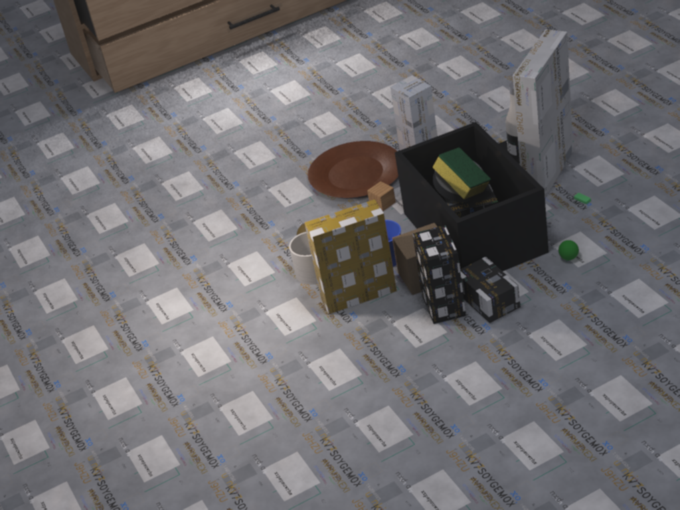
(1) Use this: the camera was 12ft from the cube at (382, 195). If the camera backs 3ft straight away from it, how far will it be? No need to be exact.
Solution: 15ft
